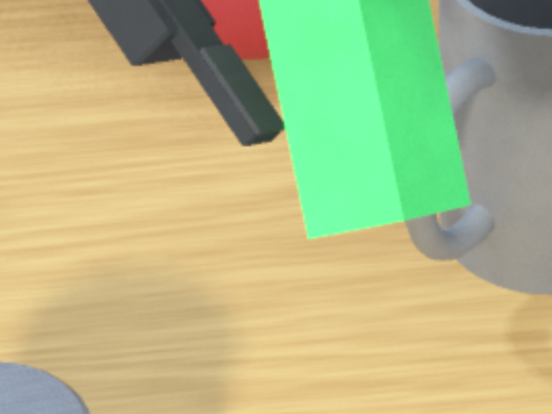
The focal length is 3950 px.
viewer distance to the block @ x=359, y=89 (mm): 950
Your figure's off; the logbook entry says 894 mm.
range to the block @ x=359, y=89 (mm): 894
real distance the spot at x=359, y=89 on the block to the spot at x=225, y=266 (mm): 313
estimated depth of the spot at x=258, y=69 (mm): 1271
